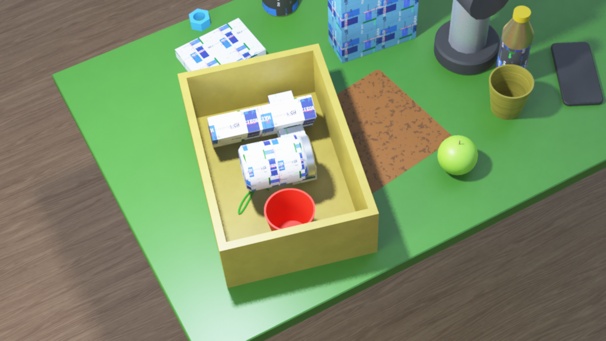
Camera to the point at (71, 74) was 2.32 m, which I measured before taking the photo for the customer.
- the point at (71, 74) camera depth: 2.32 m
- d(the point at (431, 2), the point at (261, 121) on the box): 0.6 m
